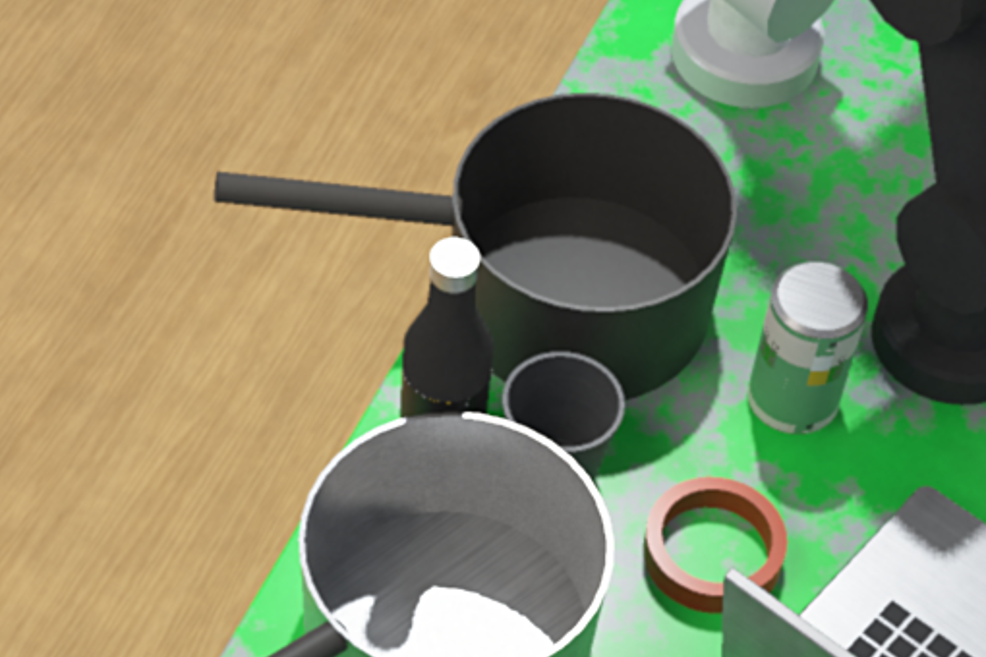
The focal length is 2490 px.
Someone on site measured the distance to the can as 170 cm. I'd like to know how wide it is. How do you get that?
Depth = 170.0 cm (as stated)
Edge pixels: (761, 334), (852, 360)
Size in pixels = √((852 − 761)² + (360 − 334)²) = 95 px
Real size = depth × size in pixels / focal length = 170.0 × 95 / 2490 = 6.5 cm
